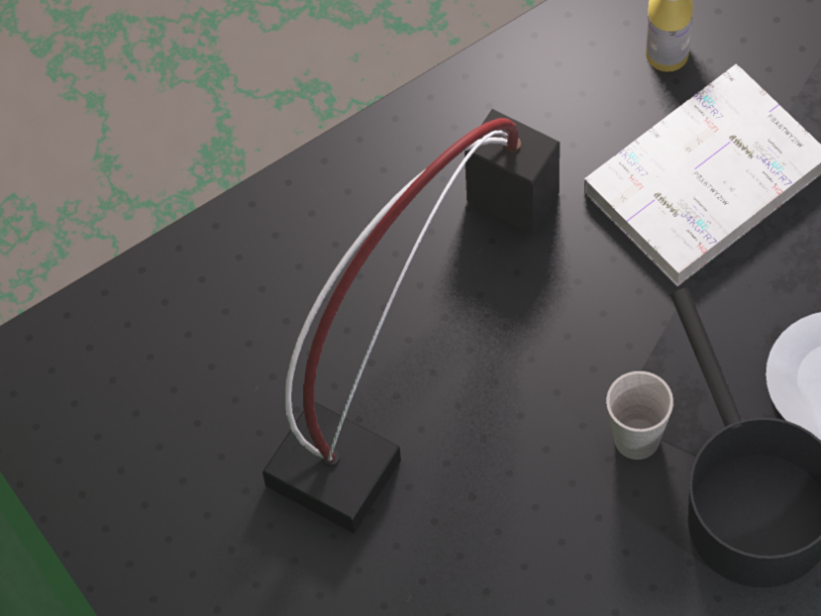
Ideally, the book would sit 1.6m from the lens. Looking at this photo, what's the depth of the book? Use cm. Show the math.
Actual size ~ 25.0 cm
Endpoints: (627, 235), (785, 111)
Apparent size = sqrt((785 - 627)**2 + (235 - 111)**2) = 201 px
Focal length ~ 2860 px
Depth = focal length * actual size / apparent size = 2860 * 25.0 / 201 = 355.7 cm
